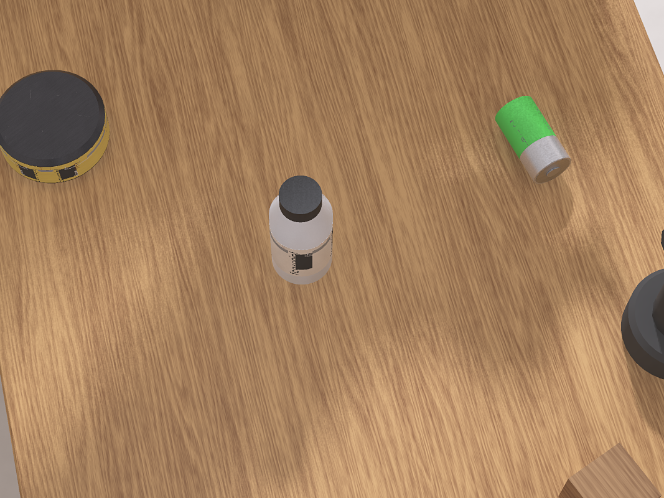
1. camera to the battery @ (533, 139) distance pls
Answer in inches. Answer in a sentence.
It's 43.5 inches away.
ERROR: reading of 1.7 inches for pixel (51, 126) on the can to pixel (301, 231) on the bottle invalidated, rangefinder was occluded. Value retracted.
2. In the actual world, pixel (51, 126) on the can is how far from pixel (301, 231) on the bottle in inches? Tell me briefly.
Somewhere around 8.8 inches.
